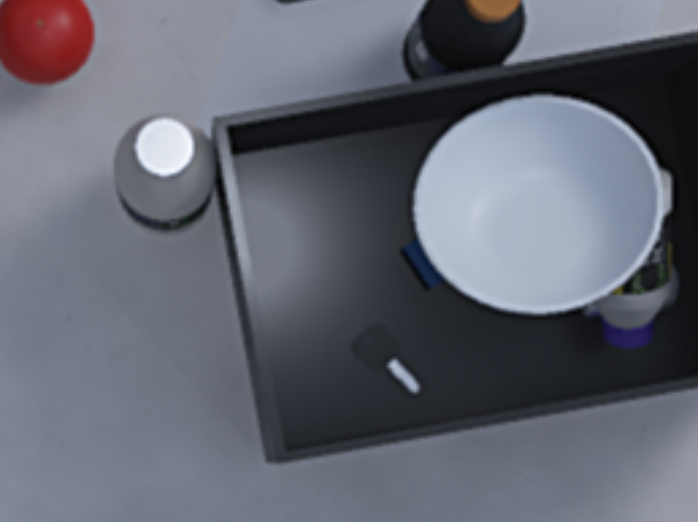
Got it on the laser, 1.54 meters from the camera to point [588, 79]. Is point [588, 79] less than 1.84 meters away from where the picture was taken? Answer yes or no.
yes

